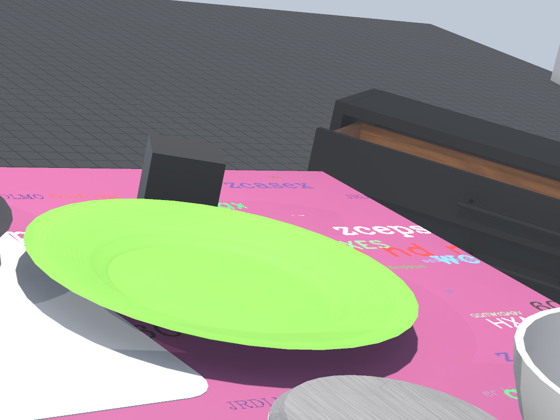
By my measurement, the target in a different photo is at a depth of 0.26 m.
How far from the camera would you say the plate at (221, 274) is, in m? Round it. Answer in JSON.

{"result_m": 0.65}

